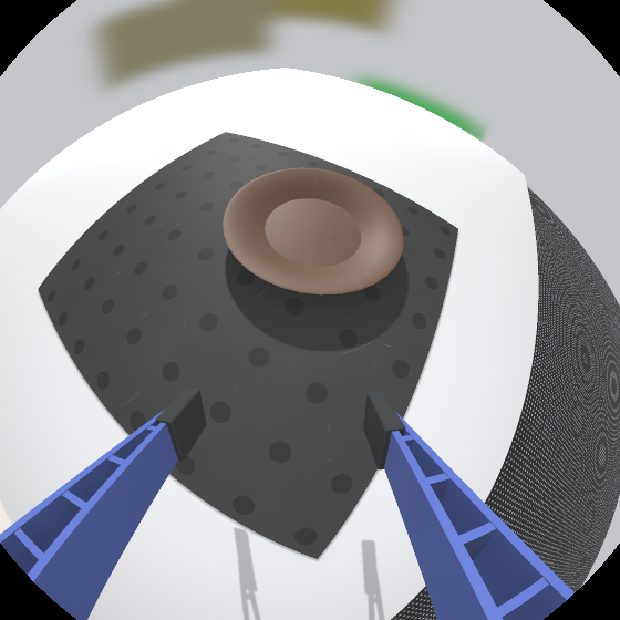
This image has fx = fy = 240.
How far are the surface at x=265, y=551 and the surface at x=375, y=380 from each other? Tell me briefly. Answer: ~5.2 inches
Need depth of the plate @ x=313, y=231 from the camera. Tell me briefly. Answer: I'd estimate 7.3 inches.
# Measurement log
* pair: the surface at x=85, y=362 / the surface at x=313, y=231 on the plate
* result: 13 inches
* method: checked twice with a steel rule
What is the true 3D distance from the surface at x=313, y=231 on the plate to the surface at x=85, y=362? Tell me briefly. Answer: Based on your figure, 13 inches.
